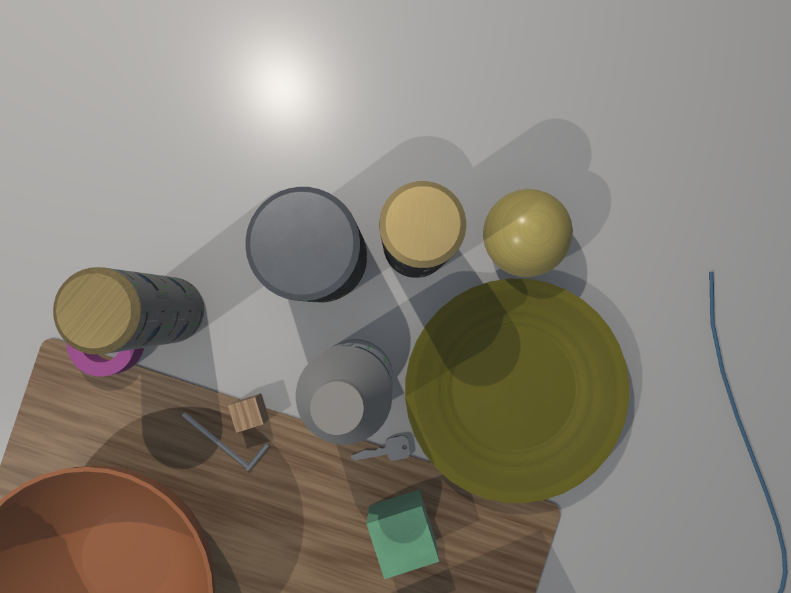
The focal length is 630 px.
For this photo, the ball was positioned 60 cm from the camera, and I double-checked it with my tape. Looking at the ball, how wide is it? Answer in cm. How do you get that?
Depth ≈ 60.0 cm (your figure)
Edges: (483, 233), (572, 233)
Span in the image = 572 - 483 = 89 px
Actual span = depth × span in the image / focal length = 60.0 × 89 / 630 = 8.5 cm
